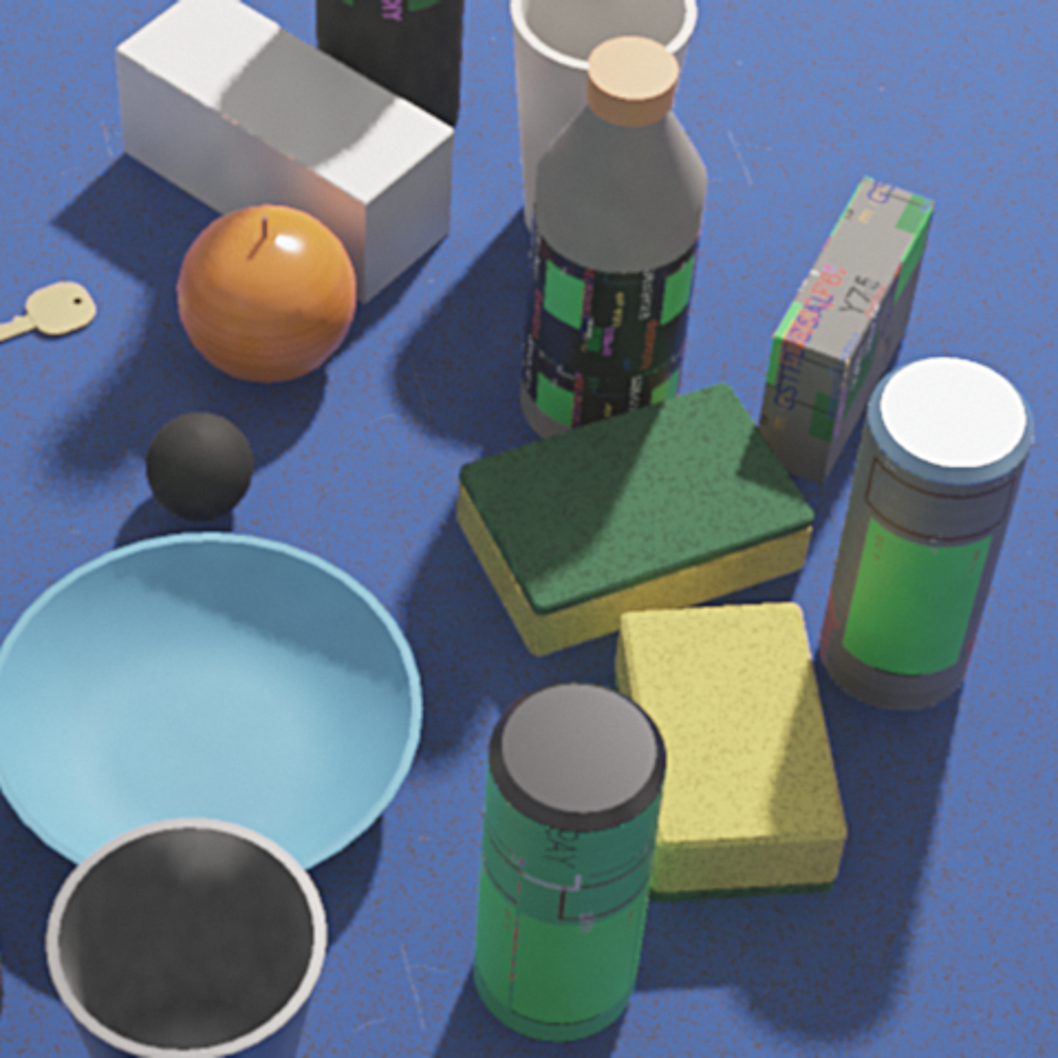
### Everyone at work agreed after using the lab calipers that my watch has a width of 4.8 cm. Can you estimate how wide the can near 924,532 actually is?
about 5.2 cm

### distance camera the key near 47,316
about 113.9 cm

